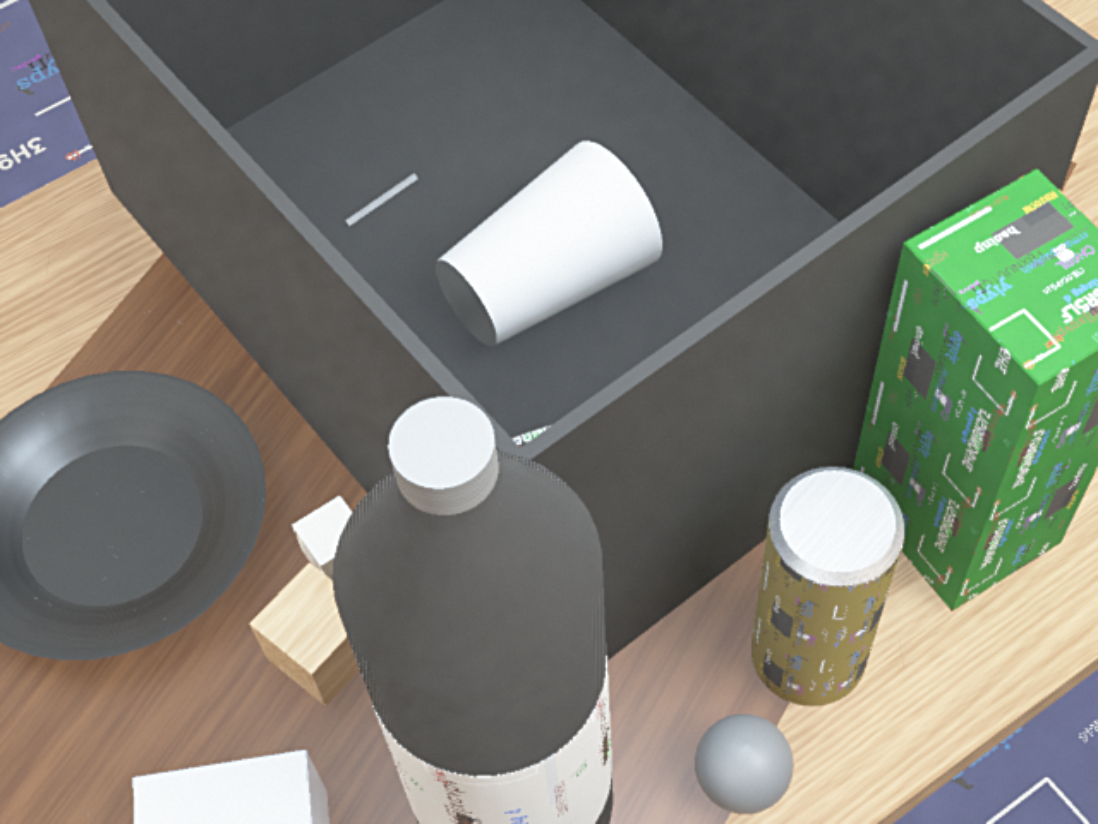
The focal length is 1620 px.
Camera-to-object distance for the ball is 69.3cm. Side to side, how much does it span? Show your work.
Distance from the camera ~ 69.3 cm (from the question)
Edge pixels: (709, 728), (779, 799)
Apparent span = sqrt((779 - 709)**2 + (799 - 728)**2) = 100 px
Physical span = distance from the camera * apparent span / focal length = 69.3 * 100 / 1620 = 4.3 cm
